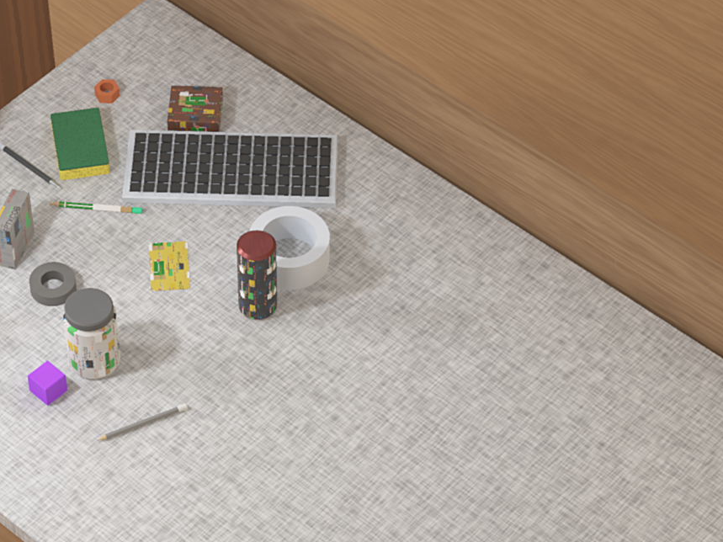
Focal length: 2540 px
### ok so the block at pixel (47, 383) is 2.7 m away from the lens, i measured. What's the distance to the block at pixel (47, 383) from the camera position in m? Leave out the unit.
2.7

